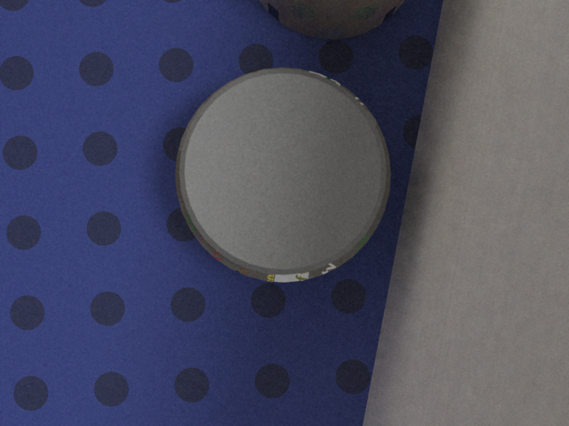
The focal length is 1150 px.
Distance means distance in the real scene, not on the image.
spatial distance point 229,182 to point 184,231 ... 100 mm
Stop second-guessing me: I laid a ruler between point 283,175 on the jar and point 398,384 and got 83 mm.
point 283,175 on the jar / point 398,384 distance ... 83 mm
